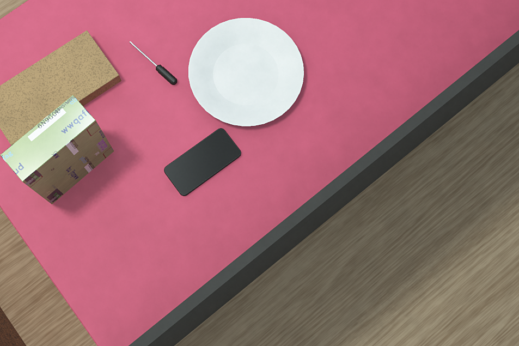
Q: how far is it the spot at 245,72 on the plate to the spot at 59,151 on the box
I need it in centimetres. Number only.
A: 46
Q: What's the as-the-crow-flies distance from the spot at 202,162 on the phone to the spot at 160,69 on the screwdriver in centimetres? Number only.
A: 22
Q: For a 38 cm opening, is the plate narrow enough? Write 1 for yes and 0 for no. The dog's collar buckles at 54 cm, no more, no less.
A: 1
